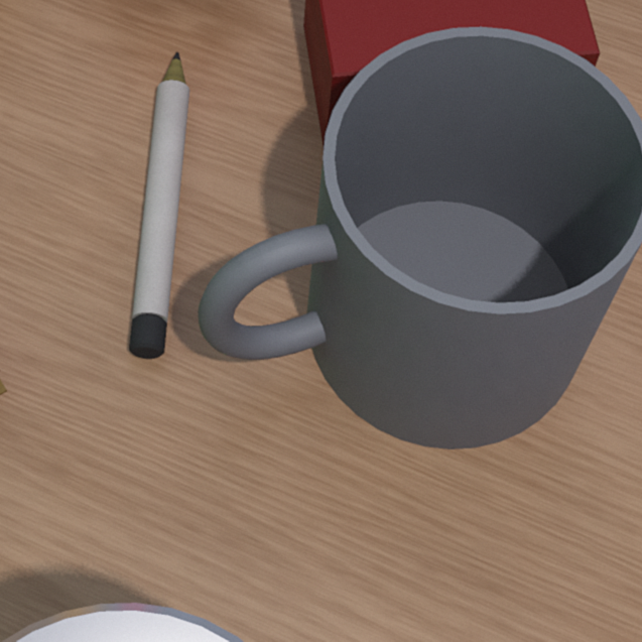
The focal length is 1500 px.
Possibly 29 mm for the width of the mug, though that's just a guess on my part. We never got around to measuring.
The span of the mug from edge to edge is 83 mm.
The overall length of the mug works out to 124 mm.
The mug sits 484 mm from the camera.
